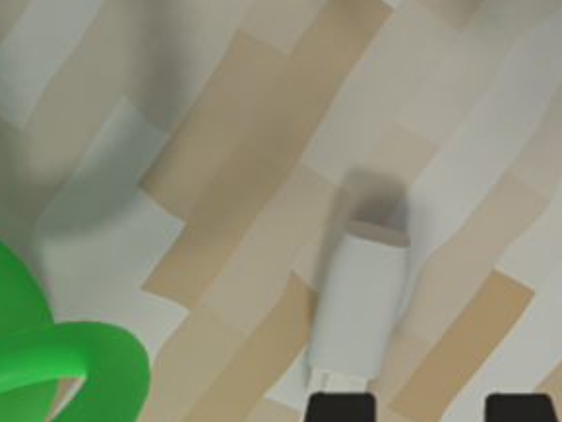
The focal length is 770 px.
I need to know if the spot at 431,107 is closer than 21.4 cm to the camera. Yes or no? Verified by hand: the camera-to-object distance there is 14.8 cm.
Yes

